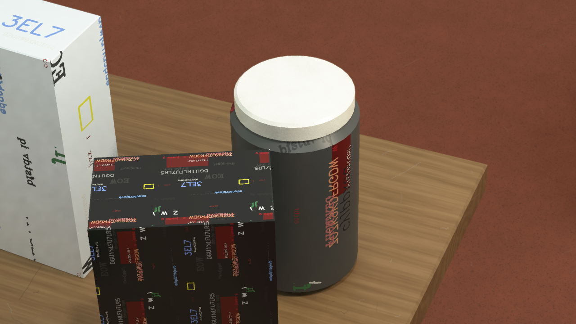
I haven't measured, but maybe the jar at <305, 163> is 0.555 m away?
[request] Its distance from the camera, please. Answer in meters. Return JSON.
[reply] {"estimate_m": 0.901}
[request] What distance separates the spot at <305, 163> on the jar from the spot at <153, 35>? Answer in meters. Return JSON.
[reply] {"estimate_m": 1.501}
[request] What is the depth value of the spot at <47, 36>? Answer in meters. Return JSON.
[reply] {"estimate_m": 0.9}
